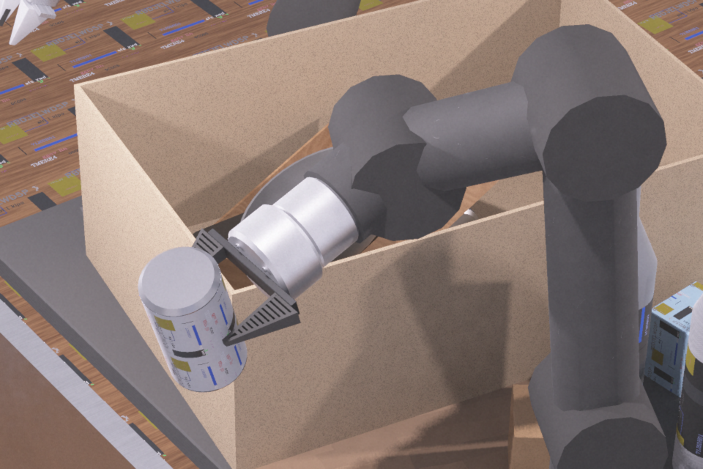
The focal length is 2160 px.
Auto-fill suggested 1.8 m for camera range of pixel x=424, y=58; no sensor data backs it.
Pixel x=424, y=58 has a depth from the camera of 2.5 m.
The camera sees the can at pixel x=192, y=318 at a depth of 1.7 m.
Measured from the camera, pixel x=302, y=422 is 2.1 m away.
